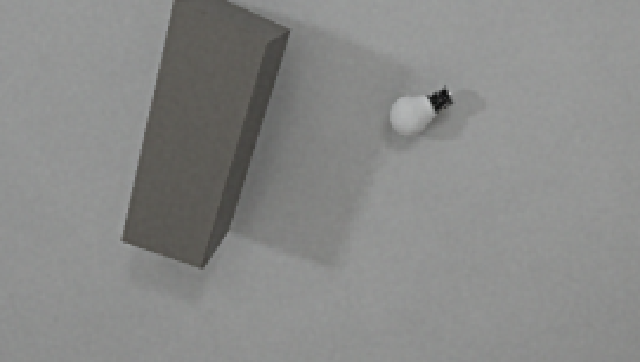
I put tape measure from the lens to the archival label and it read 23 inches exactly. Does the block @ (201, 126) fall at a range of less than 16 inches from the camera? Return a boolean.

true

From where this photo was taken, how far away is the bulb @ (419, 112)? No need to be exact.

The depth is 14 inches.

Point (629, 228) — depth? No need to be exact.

Its depth is about 15 inches.

